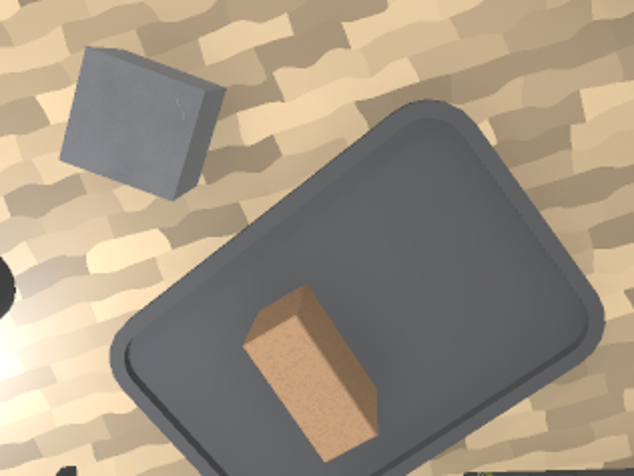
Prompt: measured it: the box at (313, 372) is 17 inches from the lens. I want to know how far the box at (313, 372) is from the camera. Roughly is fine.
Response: 17 inches.

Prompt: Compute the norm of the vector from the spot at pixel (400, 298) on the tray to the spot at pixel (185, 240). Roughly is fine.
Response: 6 inches.

